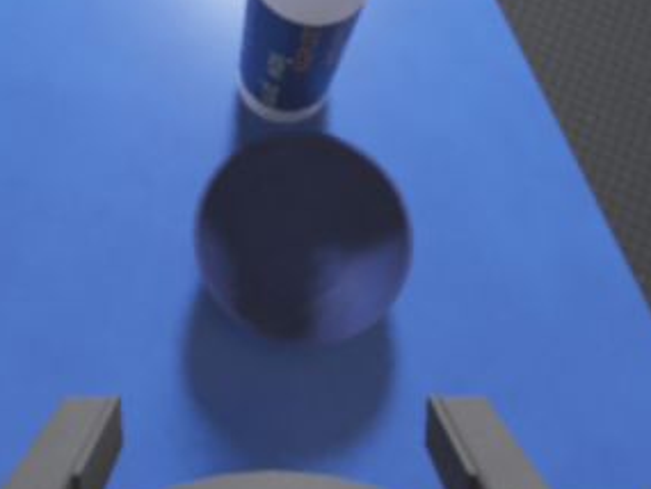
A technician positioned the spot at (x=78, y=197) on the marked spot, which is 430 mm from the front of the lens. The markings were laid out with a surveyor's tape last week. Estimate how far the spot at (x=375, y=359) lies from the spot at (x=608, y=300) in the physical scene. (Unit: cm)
Roughly 19.5 cm
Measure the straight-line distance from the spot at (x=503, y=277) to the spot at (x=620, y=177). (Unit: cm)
Roughly 130.8 cm
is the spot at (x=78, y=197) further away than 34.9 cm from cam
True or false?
True
